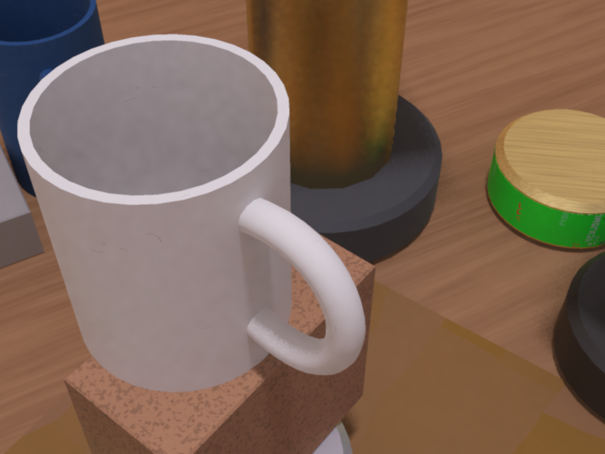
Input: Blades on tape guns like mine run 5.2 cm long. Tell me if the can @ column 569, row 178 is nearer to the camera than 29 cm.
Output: No
